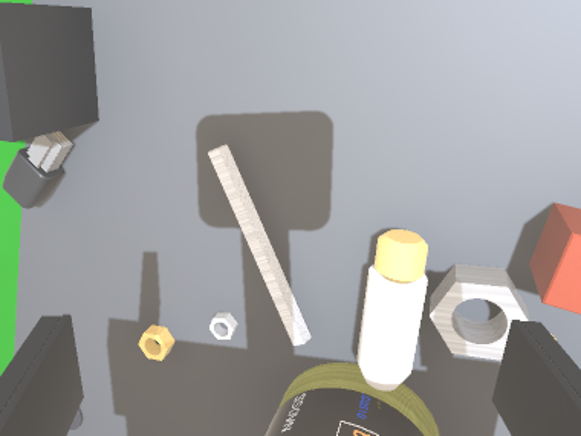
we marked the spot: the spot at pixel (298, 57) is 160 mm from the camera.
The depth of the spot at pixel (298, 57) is 160 mm.
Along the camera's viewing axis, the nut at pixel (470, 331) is 168 mm out.
